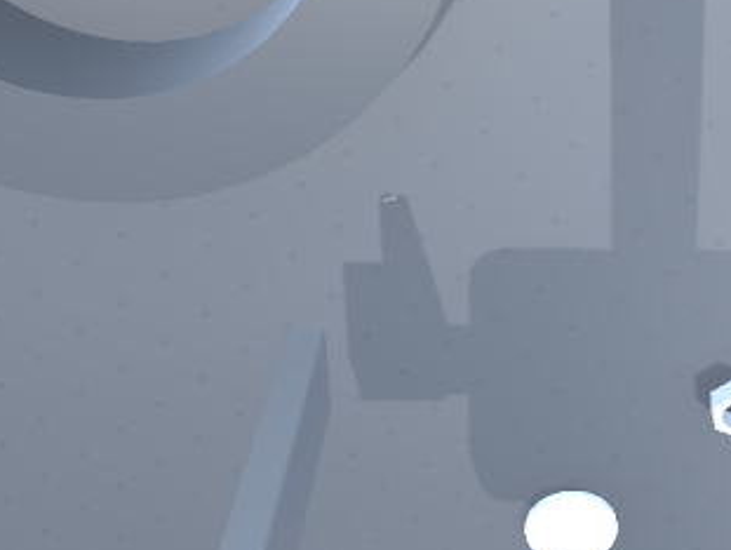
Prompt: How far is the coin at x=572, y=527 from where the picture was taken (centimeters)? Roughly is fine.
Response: 24 centimetres

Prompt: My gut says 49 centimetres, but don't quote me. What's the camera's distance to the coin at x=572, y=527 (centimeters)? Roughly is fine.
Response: 24 centimetres

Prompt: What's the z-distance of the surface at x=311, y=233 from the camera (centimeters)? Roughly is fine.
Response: 21 centimetres

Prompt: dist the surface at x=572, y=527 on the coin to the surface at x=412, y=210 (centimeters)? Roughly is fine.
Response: 9 centimetres

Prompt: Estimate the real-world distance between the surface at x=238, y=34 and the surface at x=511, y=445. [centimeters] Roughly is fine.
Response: 11 centimetres

